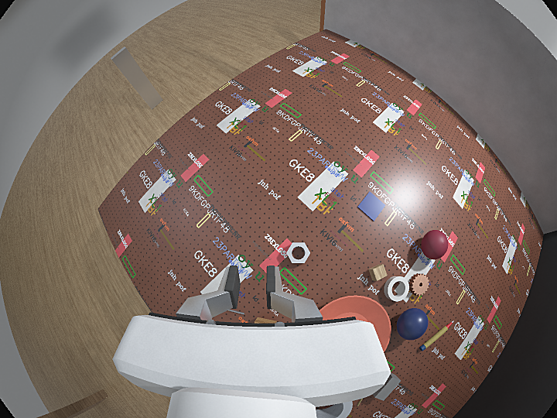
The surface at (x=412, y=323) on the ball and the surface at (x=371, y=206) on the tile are 25.2 centimeters apart.
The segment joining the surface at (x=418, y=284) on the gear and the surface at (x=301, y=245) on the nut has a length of 26.4 centimeters.
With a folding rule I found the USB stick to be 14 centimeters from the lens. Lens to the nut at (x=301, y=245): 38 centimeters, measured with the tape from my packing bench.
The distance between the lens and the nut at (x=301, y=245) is 38 centimeters.
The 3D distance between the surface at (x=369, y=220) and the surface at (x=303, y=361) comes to 37.9 centimeters.
